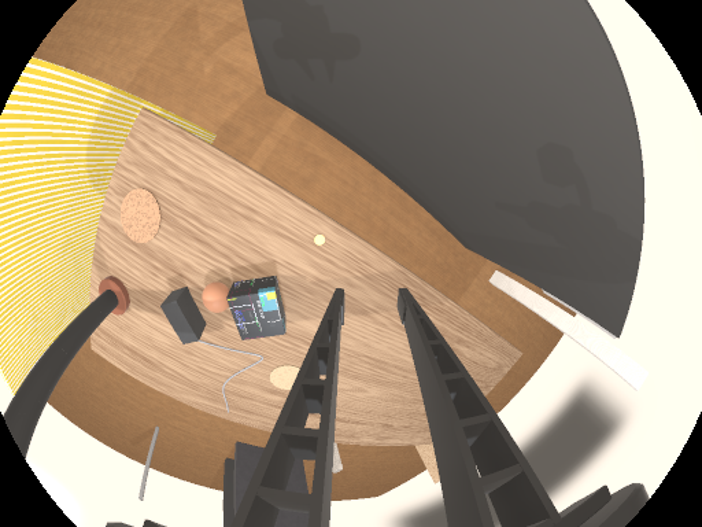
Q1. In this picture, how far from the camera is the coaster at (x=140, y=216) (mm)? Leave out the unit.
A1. 311

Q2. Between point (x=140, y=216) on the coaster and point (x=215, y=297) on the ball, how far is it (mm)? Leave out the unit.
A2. 221

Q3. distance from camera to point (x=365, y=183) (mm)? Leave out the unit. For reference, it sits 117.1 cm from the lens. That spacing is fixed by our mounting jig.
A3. 1171

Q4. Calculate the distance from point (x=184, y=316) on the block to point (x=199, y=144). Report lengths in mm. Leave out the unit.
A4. 302

